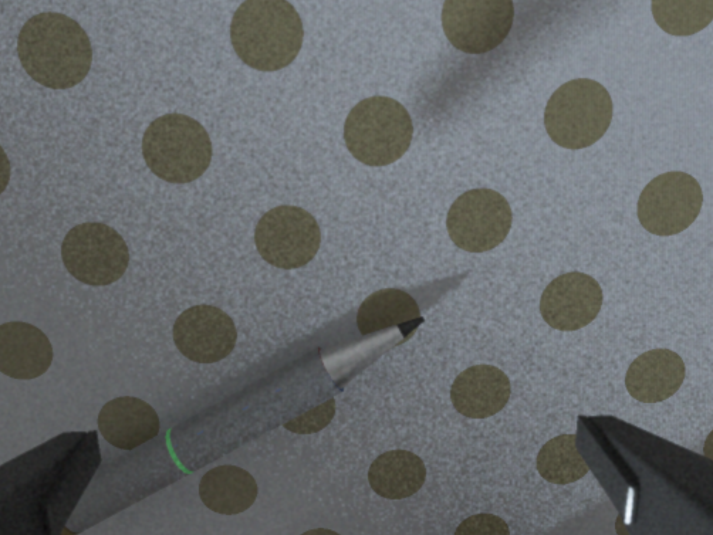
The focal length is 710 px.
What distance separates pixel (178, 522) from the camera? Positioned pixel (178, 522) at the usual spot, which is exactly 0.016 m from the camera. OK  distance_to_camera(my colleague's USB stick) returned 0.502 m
0.016 m can't be right. It looks like about 0.216 m.
